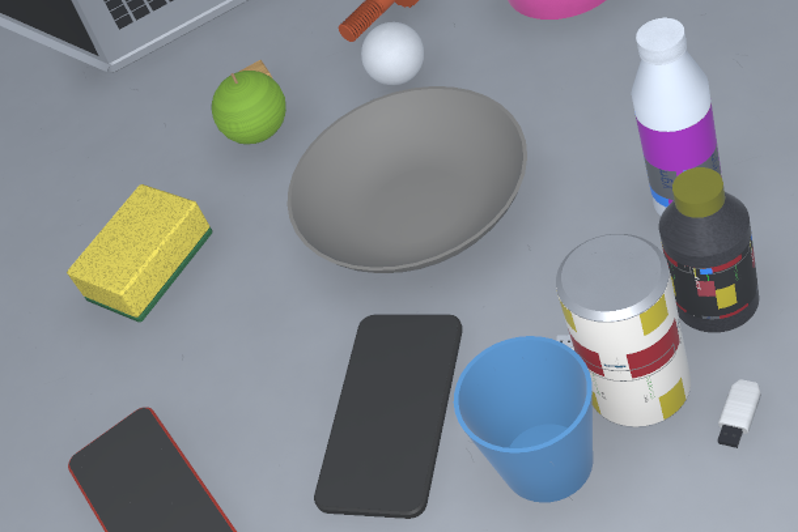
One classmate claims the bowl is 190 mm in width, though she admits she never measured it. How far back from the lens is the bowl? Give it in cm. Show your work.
Actual size ≈ 18.7 cm
Opposite edges: (298, 235), (518, 125)
Size in the image = √((518 - 298)² + (235 - 125)²) = 246 px
Focal length ≈ 1330 px
Depth = focal length · actual size / size in the image = 1330 · 18.7 / 246 = 101.1 cm
